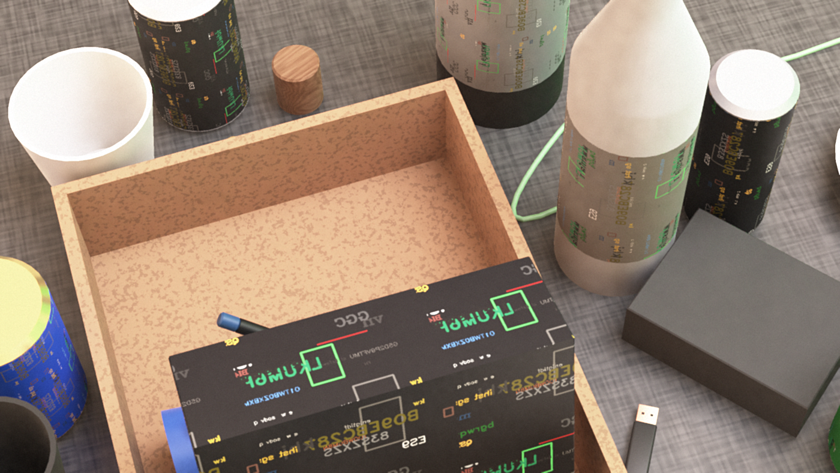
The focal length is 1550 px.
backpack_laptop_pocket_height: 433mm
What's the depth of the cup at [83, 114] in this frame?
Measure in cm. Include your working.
Actual span ≈ 8.8 cm
Edges: (13, 131), (151, 93)
Span in pixels = √((151 - 13)² + (131 - 93)²) = 143 px
Distance from the camera = focal length × actual span / span in pixels = 1550 × 8.8 / 143 = 95.4 cm
